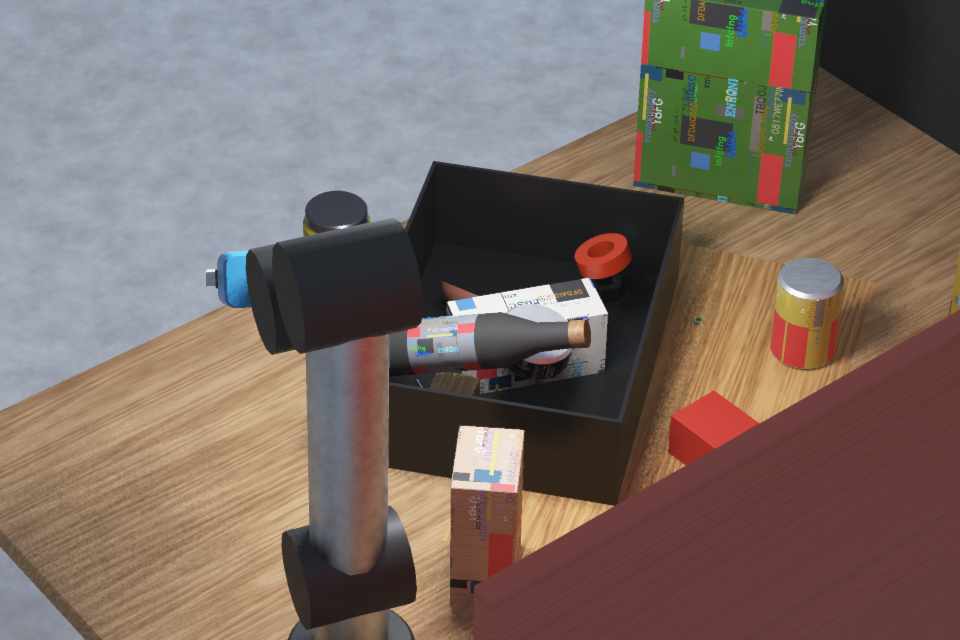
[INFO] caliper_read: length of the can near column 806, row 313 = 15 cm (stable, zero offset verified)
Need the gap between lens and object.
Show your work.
Actual size: about 15.0 cm (from the question)
Edges: (800, 368), (813, 258)
Size in the image = sqrt((813 - 800)^2 + (368 - 258)^2) = 111 px
Focal length: about 2510 px
Distance = focal length * actual size / size in the image = 2510 * 15.0 / 111 = 339.2 cm
